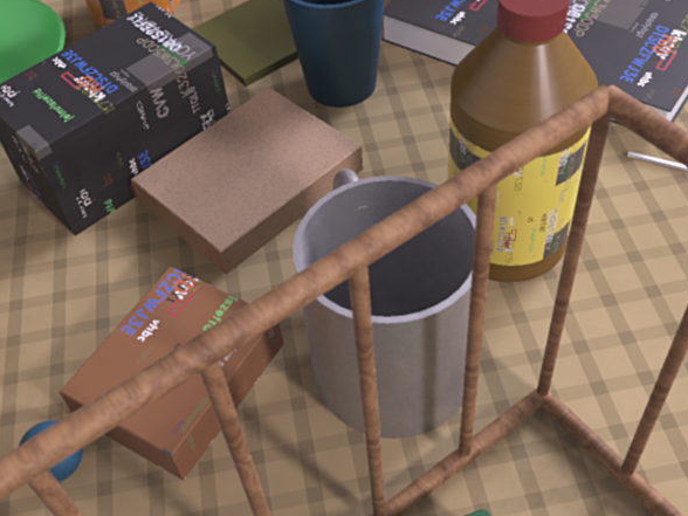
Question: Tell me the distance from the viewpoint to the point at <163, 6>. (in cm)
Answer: About 62.6 cm

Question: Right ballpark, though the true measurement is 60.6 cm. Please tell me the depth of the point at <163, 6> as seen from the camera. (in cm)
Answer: 60.6 cm

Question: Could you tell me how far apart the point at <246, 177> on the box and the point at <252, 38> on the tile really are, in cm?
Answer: About 14.8 cm

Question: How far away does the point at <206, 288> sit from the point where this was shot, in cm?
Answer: About 43.1 cm

